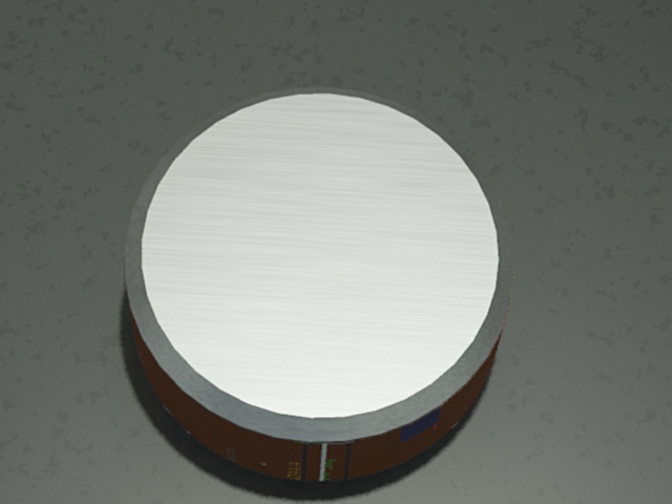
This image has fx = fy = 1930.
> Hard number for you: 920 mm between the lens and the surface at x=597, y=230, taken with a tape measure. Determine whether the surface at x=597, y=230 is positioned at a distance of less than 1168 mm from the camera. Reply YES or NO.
YES
